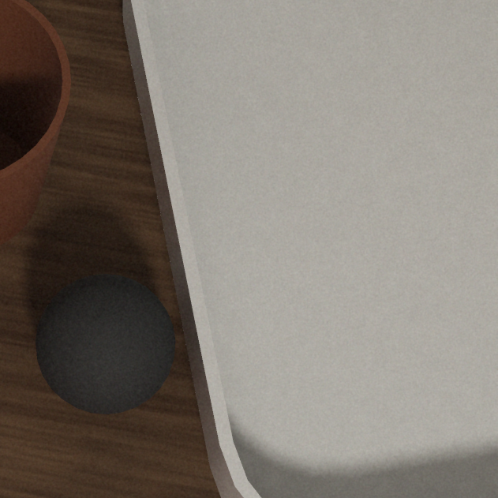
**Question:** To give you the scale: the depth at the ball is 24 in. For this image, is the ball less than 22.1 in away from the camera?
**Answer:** nope

